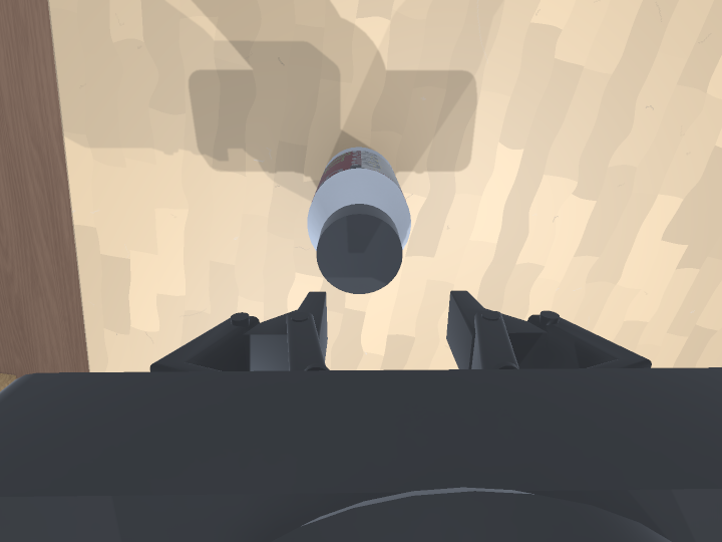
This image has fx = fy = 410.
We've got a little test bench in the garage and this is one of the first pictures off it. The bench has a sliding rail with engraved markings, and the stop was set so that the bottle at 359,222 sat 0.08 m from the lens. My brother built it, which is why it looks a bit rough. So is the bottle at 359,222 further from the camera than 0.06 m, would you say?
yes

